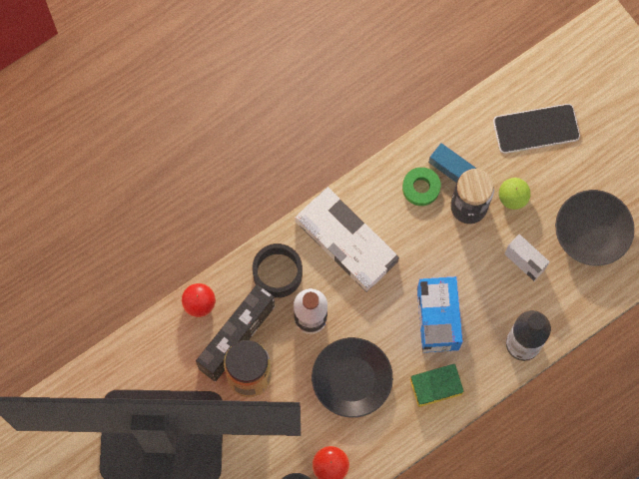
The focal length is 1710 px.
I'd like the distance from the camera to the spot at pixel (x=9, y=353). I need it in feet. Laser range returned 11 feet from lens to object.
11
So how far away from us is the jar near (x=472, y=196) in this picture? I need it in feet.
8.9
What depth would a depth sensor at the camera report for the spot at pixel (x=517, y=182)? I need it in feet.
9.2
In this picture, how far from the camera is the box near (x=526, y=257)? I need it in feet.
9
